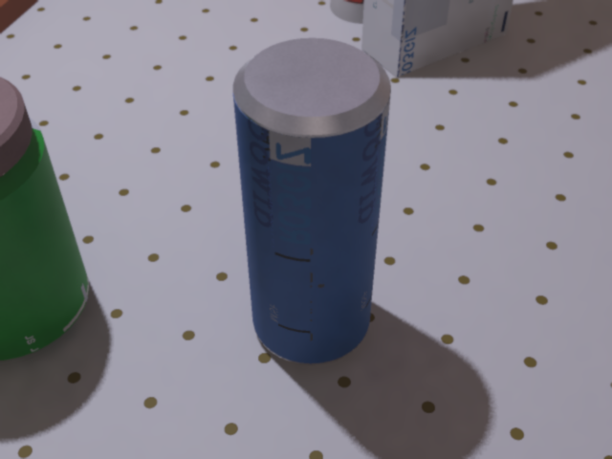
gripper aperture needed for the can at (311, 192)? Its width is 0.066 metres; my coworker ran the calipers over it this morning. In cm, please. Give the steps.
Real size = 6.6 cm (from the question)
Answer: 6.6 cm
